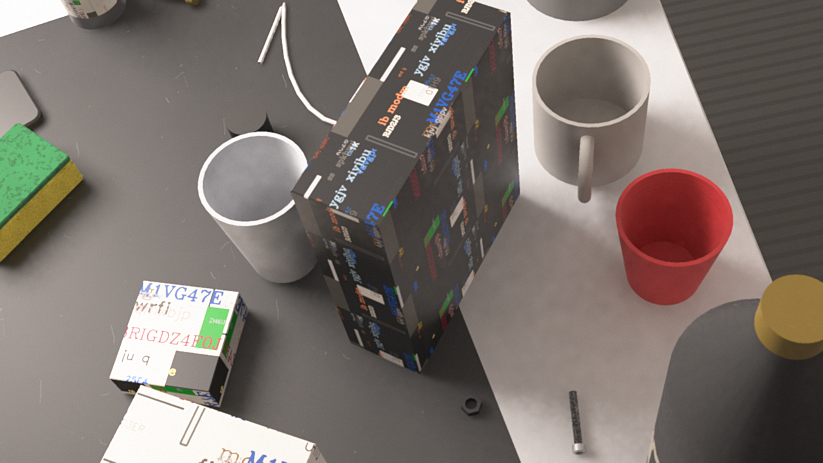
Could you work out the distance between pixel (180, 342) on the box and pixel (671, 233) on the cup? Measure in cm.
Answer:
Estimated: 36.5 cm.
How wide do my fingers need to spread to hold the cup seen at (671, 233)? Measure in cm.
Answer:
Approximately 7.5 cm.
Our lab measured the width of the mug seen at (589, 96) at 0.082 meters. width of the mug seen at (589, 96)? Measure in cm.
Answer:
The stated value is 8.2 cm.
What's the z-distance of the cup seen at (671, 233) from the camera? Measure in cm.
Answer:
77.4 cm from the camera.
